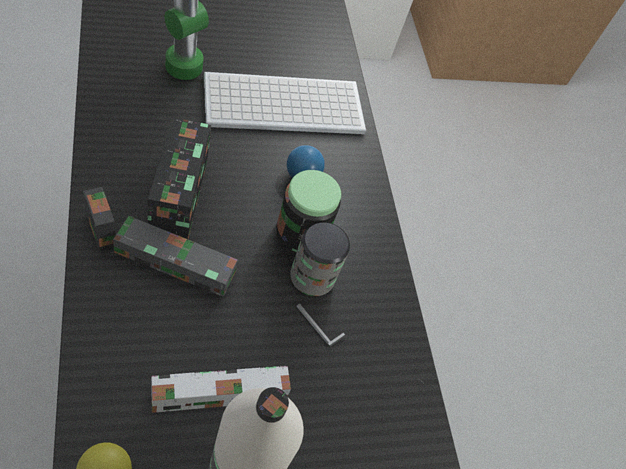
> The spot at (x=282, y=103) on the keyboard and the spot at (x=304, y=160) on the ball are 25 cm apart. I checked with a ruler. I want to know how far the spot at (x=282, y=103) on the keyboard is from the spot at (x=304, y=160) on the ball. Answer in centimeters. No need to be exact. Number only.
25
